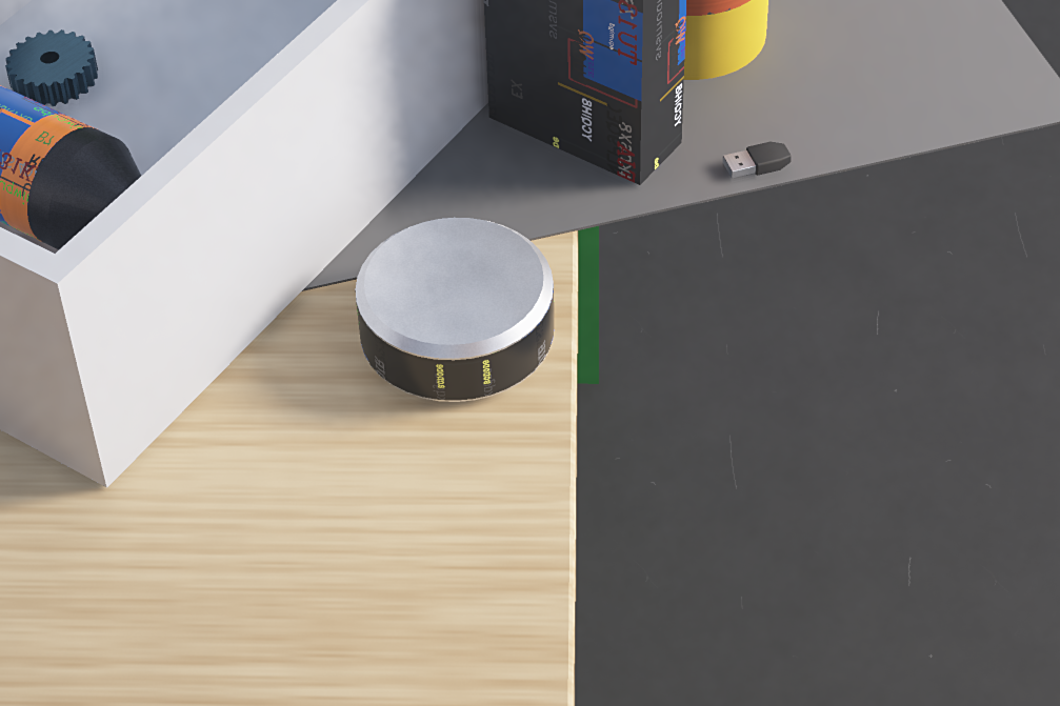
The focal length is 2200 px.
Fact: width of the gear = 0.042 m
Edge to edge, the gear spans 0.042 m.
